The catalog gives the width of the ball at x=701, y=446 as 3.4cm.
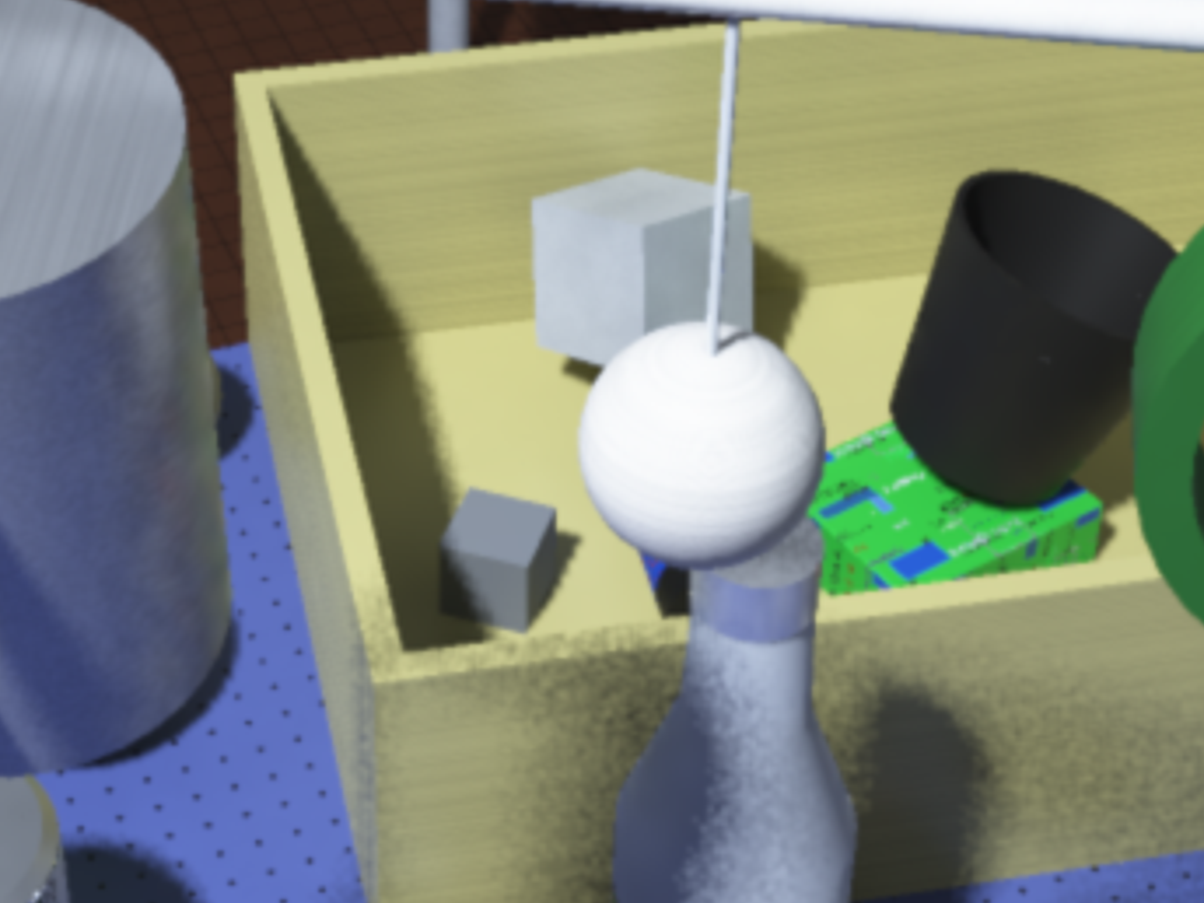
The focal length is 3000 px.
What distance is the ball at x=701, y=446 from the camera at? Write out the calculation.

Real size ≈ 3.4 cm (given)
Edges: (579, 446), (824, 446)
Size in pixels = 824 − 579 = 245 px
Depth = focal length × real size / size in pixels = 3000 × 3.4 / 245 = 41.6 cm
